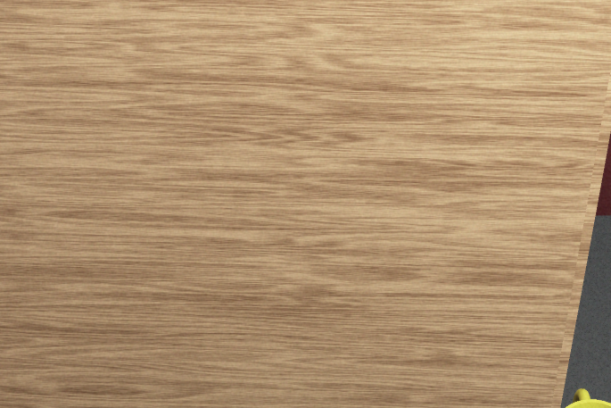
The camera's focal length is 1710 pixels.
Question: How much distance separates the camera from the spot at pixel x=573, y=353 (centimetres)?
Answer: 167.9 centimeters

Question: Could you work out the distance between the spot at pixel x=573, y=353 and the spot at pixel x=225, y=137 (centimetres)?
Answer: 59.4 centimeters

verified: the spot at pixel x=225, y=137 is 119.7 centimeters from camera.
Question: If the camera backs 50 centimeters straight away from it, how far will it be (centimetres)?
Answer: 169.7 centimeters

